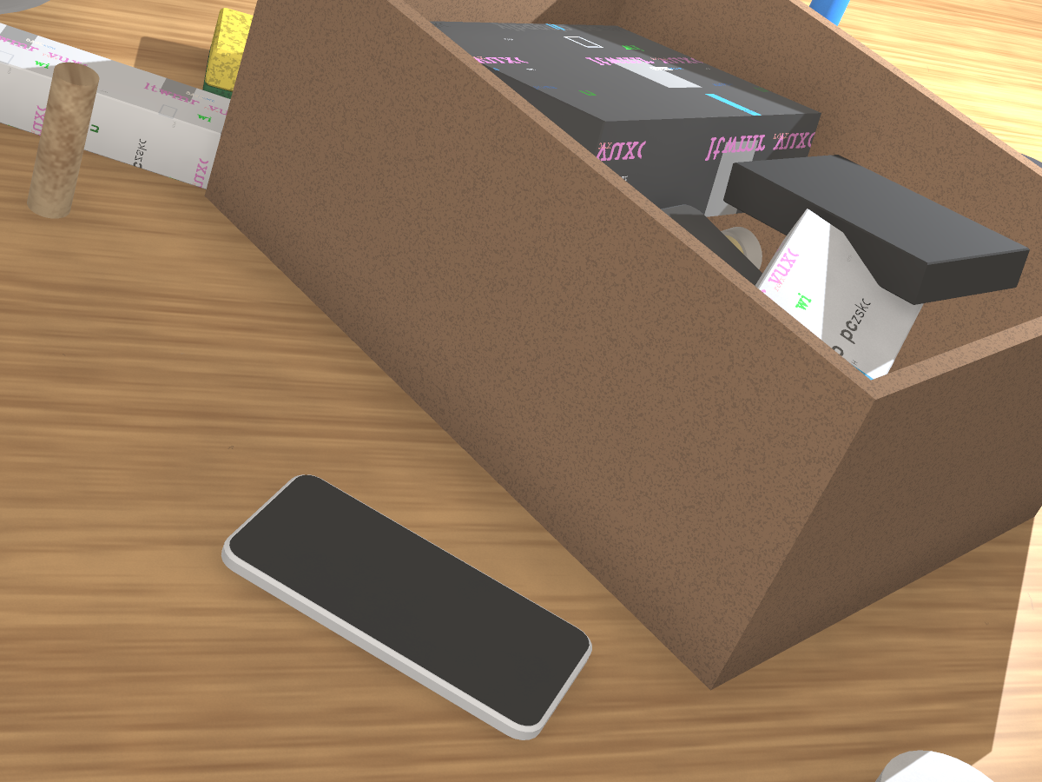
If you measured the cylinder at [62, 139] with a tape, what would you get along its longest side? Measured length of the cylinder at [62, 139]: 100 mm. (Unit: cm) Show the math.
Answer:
Physical size = 10.0 cm, as given
There's nothing to calculate: the length is 10.0 cm.
